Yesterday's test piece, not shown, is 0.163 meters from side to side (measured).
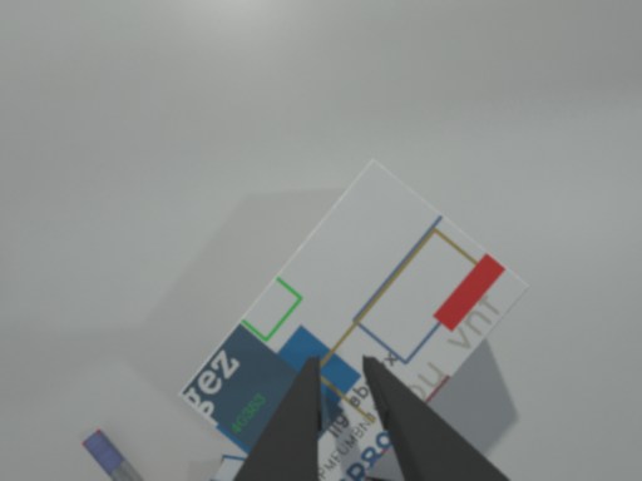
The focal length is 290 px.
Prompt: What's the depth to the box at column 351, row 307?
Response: ~0.119 meters

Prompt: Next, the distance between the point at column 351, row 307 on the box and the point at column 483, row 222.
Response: ~0.117 meters

